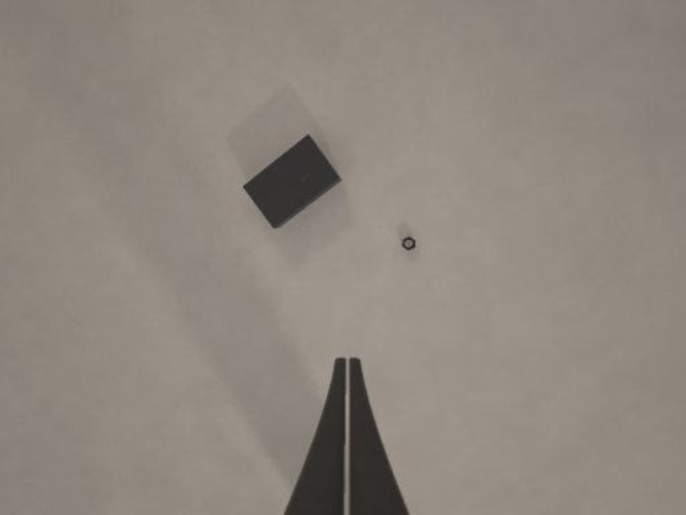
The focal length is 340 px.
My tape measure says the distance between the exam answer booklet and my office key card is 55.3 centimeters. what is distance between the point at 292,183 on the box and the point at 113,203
Around 21.4 centimeters.
